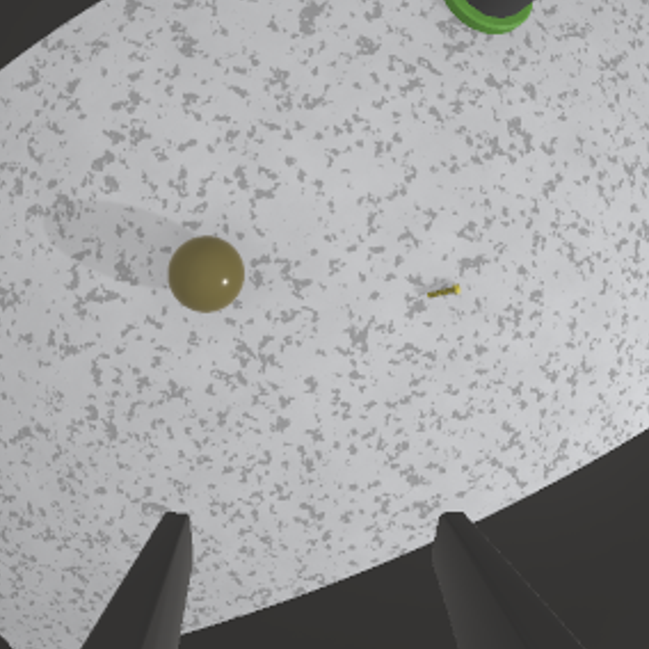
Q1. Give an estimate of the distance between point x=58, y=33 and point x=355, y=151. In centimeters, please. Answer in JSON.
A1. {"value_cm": 31.4}

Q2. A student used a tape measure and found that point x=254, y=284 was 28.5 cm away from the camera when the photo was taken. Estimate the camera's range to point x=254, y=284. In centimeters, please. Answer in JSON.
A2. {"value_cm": 28.5}

